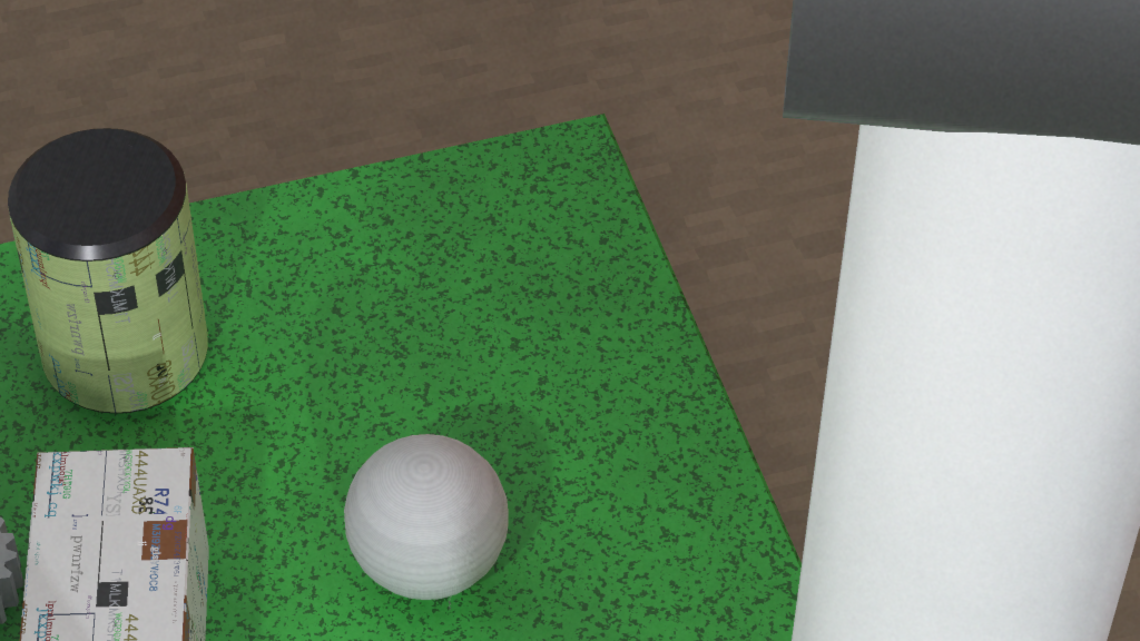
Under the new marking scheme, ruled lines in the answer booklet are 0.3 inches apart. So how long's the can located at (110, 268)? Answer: 4.9 inches.
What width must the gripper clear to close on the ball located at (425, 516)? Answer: 2.6 inches.
